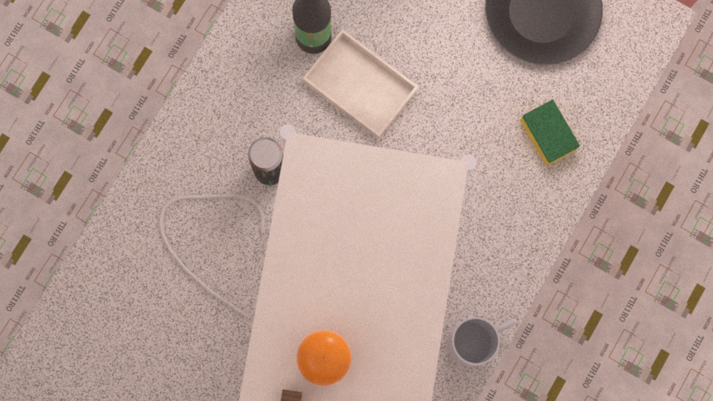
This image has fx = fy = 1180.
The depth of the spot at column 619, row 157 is 2.7 m.
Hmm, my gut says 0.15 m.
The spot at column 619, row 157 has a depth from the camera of 2.7 m.
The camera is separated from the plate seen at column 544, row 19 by 1.97 m.
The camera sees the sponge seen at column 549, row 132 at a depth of 1.91 m.
